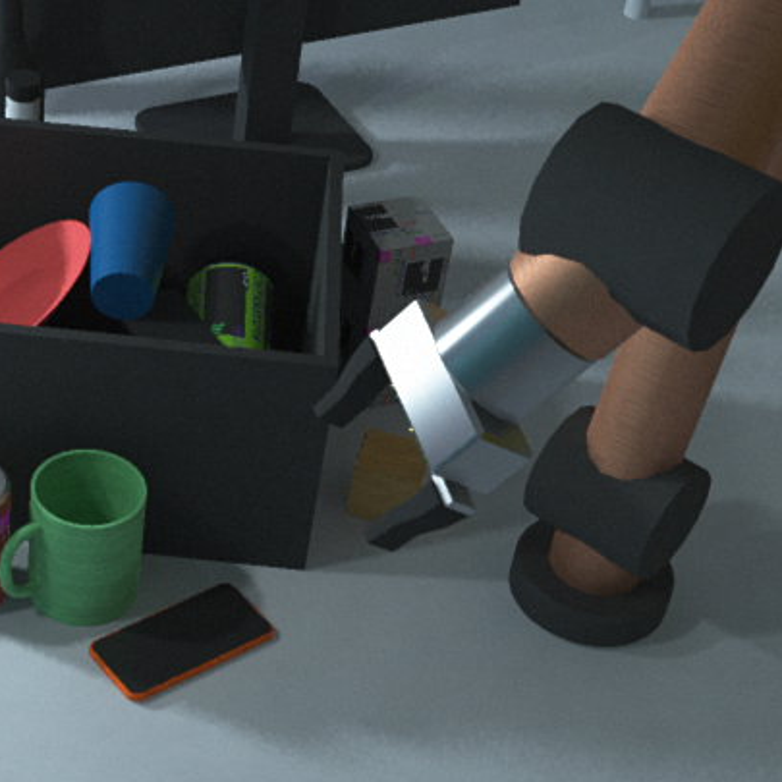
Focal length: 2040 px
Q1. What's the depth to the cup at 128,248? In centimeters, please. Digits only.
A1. 167

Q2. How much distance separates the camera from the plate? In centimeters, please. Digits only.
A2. 179

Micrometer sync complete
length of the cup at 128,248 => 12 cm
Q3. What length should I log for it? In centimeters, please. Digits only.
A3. 12

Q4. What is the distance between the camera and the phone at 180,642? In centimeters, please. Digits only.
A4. 165

